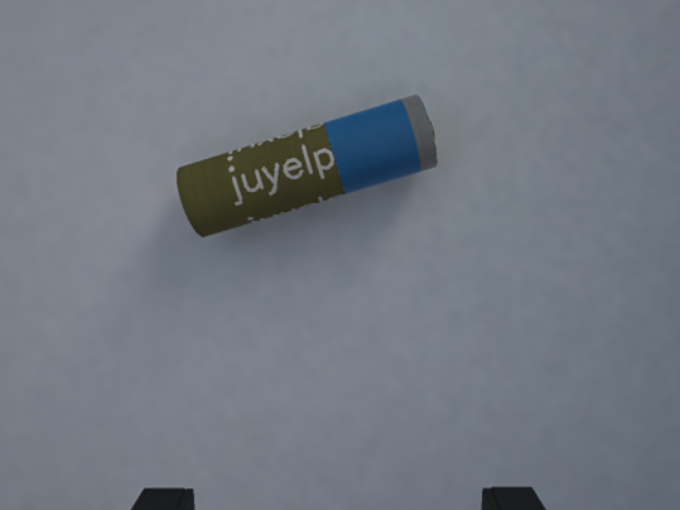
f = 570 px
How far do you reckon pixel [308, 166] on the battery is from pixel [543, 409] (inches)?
4.5 in
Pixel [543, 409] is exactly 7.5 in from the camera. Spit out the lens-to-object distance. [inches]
7.5 in
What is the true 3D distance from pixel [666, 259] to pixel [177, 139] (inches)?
6.1 in
